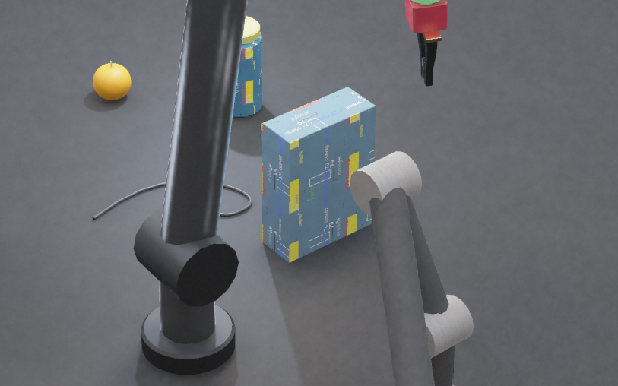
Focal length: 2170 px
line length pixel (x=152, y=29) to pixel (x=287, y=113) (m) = 0.6
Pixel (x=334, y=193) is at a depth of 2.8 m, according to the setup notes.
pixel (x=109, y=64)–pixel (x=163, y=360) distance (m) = 0.6
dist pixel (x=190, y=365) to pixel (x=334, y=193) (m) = 0.3
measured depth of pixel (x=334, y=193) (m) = 2.8
